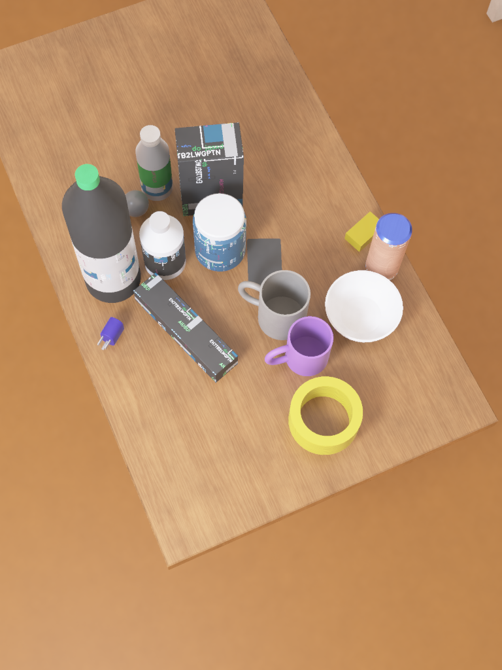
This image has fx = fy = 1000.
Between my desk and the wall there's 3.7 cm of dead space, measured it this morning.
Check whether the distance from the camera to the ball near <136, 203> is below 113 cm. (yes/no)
no

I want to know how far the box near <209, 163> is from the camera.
148 cm

